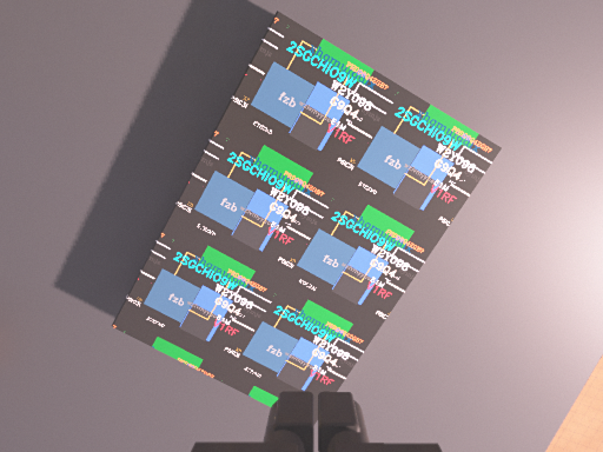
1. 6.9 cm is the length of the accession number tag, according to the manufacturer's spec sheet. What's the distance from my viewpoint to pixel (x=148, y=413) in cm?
36.4
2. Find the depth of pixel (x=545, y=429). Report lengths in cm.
36.4
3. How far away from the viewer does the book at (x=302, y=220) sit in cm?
29.2
